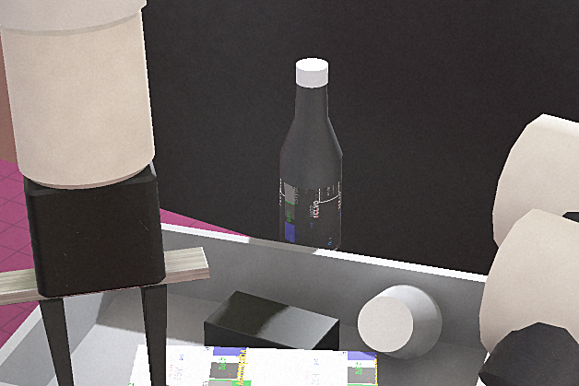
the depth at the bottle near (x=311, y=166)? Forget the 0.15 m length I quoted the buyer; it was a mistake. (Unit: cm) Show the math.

True size: about 18.5 cm
Endpoints: (310, 58), (310, 246)
Size in the image = 246 - 58 = 188 px
Focal length: about 1470 px
Distance = focal length * true size / size in the image = 1470 * 18.5 / 188 = 144.7 cm
